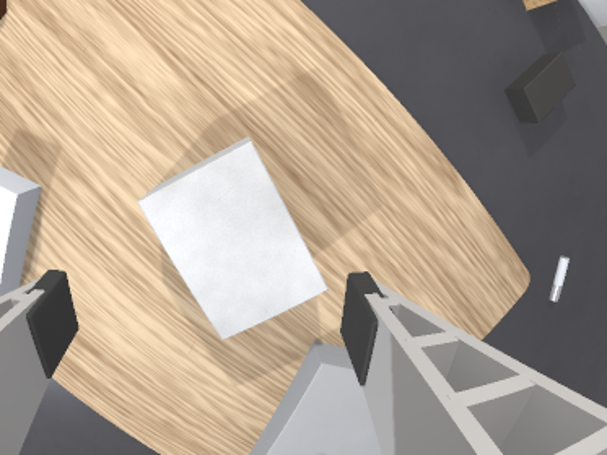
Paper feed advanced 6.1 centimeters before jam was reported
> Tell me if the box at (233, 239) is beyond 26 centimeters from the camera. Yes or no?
no
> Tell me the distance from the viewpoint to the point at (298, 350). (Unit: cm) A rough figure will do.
The camera is 30 centimeters from the point at (298, 350).
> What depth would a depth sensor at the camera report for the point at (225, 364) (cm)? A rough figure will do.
29 centimeters.
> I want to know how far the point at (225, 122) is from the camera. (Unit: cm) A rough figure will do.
Maybe 24 centimeters.
